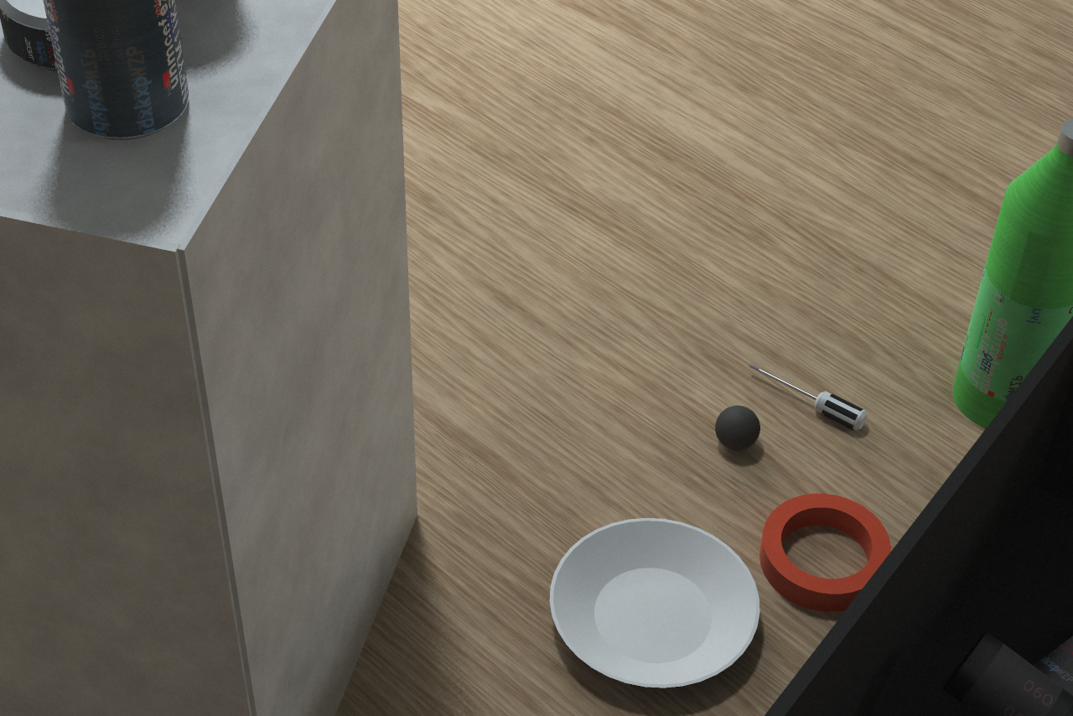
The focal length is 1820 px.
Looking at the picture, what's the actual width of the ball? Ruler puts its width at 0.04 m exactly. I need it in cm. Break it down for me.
Physical span = 4.0 cm (given)
Answer: 4.0 cm
